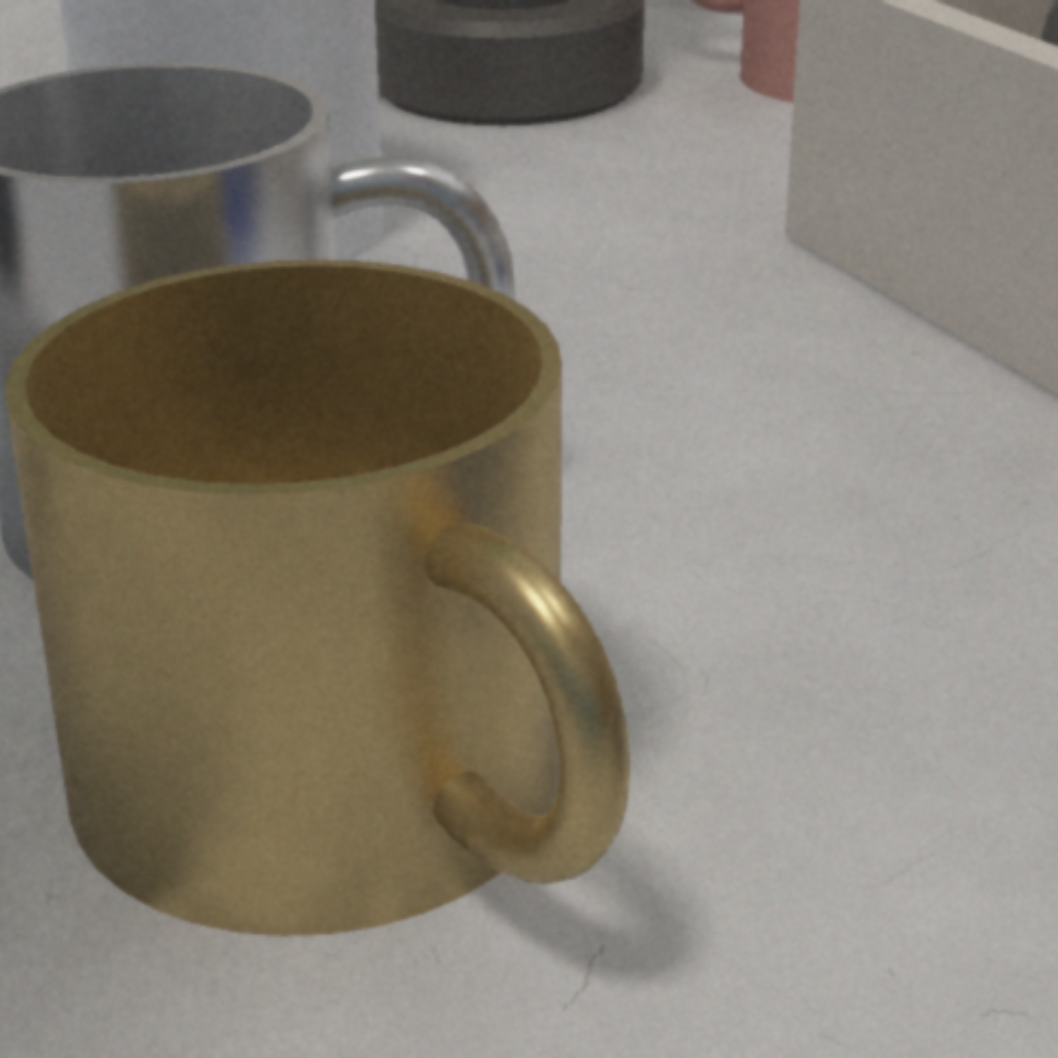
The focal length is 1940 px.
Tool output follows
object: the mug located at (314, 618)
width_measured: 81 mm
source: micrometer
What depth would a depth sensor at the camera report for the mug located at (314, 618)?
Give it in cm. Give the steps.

Real size = 8.1 cm (your figure)
Edges: (43, 635), (560, 557)
Size in pixels = sqrt((560 - 43)**2 + (635 - 557)**2) = 523 px
Depth = focal length * real size / size in pixels = 1940 * 8.1 / 523 = 30.0 cm
